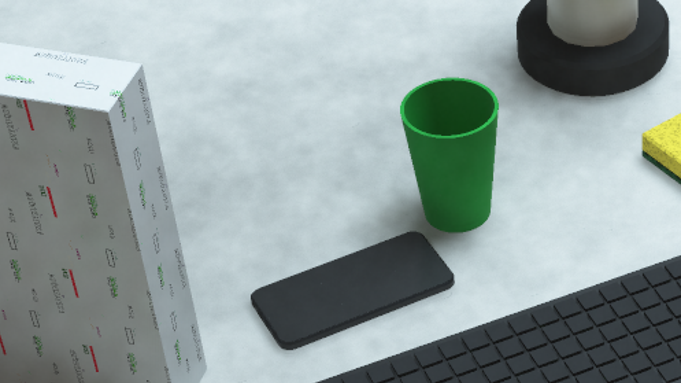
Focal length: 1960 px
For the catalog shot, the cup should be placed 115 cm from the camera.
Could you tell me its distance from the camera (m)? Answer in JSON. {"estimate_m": 1.5}
